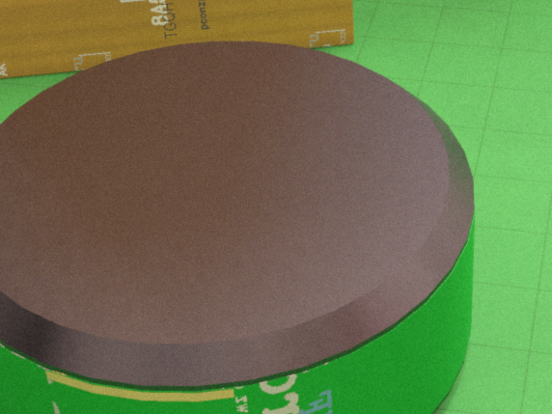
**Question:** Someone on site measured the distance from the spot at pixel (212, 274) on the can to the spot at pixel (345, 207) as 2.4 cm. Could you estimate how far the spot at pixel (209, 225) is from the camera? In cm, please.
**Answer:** 21

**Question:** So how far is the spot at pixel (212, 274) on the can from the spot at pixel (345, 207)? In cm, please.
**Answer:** 2.4

